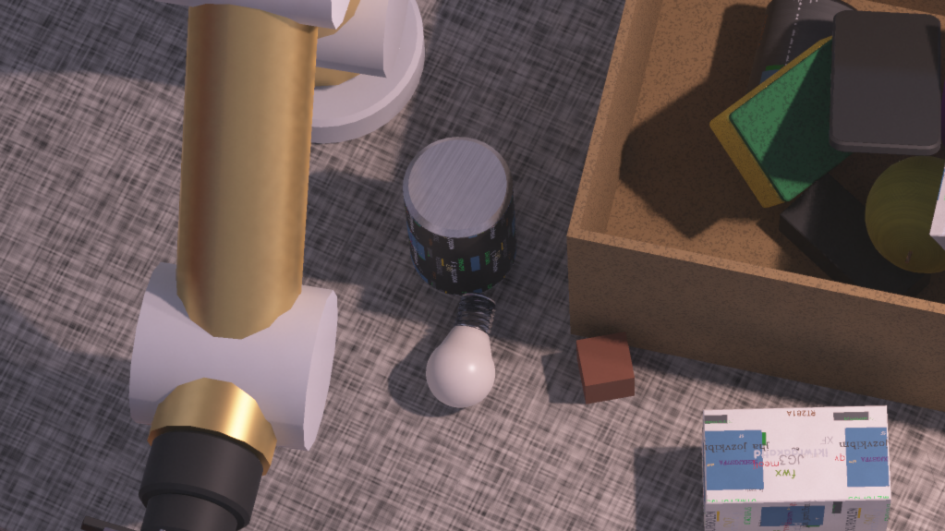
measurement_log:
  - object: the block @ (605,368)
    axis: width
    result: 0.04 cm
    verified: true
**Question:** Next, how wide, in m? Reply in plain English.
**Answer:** It looks closer to 0.04m, so I'd double-check that 0.04 cm.

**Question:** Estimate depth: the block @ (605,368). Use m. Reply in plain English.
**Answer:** The block @ (605,368) sits about 2.97m away.

